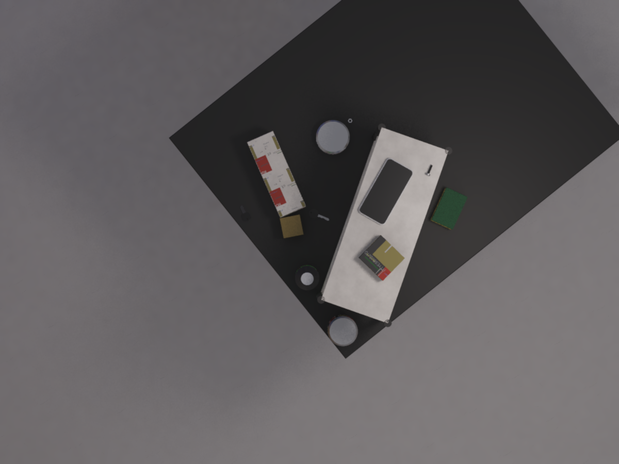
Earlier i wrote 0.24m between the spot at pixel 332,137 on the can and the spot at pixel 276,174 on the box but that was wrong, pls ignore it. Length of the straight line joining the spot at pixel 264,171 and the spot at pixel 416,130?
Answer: 0.41m.
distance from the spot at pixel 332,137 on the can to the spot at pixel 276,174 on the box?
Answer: 0.17m.
